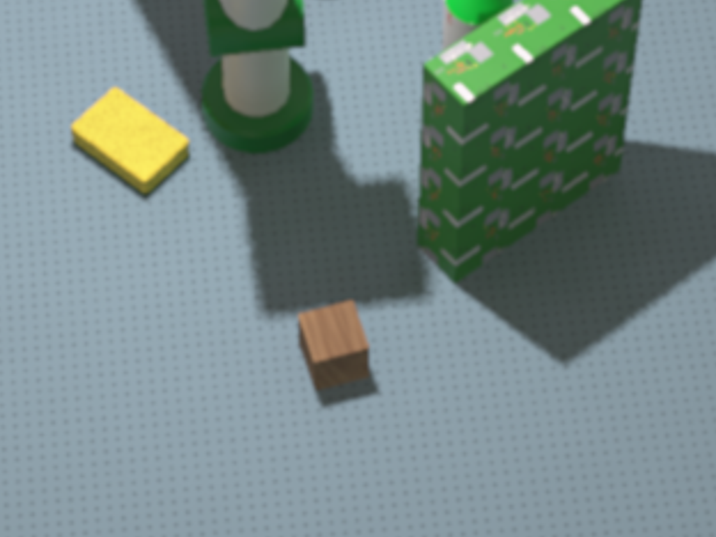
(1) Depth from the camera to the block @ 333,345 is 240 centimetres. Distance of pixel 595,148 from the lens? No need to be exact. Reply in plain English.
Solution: The distance between the lens and pixel 595,148 is 248 centimetres.
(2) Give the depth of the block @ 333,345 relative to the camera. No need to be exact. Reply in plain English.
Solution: The camera is separated from the block @ 333,345 by 240 centimetres.
